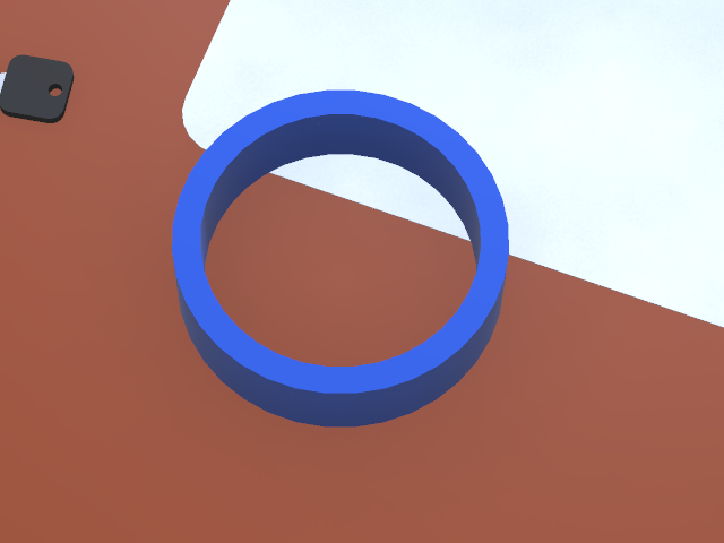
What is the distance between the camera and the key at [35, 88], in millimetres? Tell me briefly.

About 777 mm.

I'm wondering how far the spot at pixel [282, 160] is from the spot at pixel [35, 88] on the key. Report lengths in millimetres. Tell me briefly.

Somewhere around 75 mm.

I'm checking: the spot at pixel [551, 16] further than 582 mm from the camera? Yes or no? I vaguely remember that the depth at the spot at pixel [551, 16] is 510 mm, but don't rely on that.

Yes.

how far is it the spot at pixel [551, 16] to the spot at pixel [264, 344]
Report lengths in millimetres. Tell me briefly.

Somewhere around 133 mm.

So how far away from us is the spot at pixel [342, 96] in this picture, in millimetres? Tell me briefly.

About 752 mm from the camera.

